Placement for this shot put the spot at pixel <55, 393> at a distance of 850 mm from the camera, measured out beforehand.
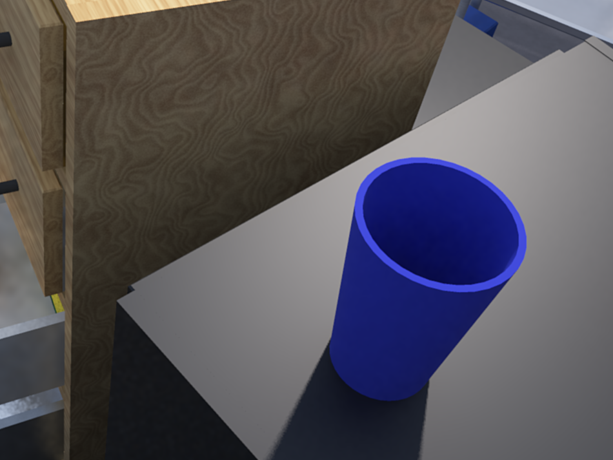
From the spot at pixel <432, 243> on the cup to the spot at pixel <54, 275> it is 307 mm.
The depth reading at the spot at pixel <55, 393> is 850 mm.
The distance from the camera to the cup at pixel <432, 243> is 401 mm.
